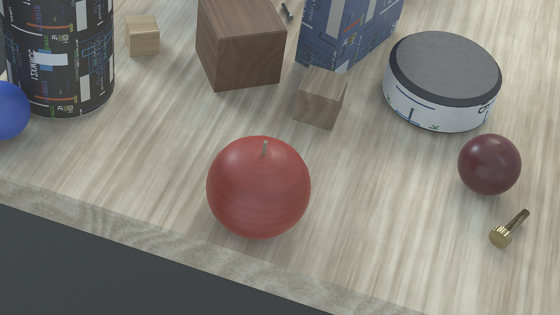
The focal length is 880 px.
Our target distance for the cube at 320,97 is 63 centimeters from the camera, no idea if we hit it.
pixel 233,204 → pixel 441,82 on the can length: 20.1 centimeters
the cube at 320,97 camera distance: 61.7 centimeters
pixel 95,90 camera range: 60.3 centimeters
